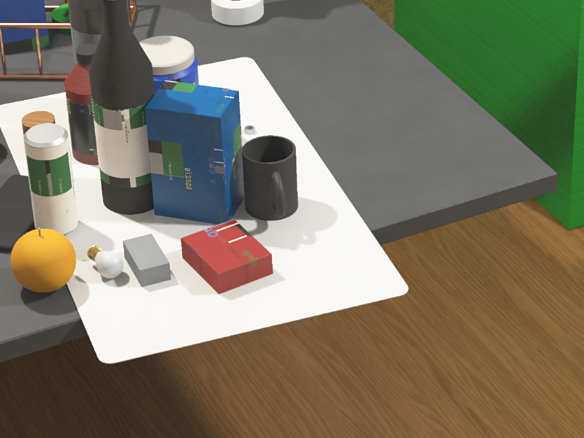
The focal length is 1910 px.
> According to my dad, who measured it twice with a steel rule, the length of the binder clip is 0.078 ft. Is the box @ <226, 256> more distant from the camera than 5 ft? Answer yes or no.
yes
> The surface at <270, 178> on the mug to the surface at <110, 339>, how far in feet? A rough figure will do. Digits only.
1
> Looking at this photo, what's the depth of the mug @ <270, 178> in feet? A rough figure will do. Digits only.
8
